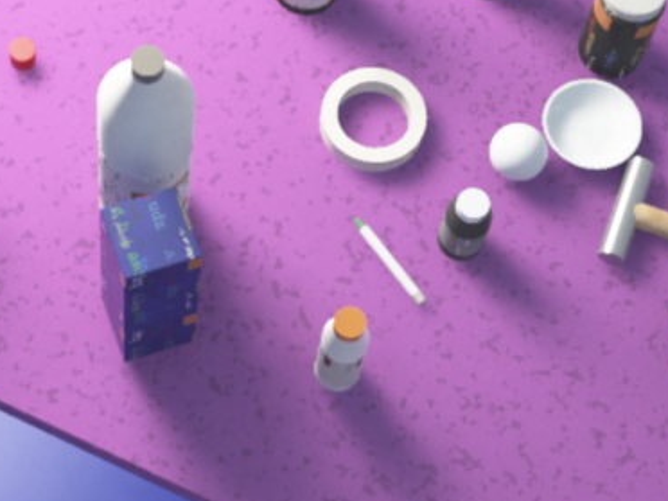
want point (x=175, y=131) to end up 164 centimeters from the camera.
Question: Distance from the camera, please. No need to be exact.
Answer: 196 centimeters

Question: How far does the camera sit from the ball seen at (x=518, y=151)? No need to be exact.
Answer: 218 centimeters

